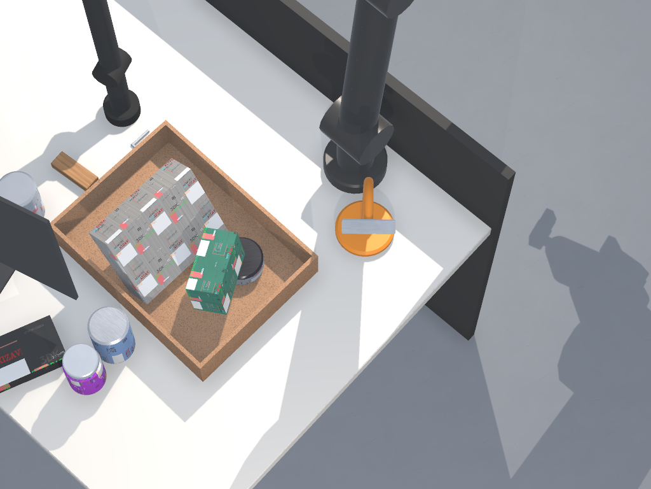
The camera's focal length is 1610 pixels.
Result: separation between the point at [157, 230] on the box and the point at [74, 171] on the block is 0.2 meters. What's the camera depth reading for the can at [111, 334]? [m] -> 2.13 meters.
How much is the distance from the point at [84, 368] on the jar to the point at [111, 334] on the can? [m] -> 0.06 meters.
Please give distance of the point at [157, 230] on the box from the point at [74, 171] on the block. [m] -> 0.2 meters.
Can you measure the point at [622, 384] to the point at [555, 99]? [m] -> 0.54 meters.
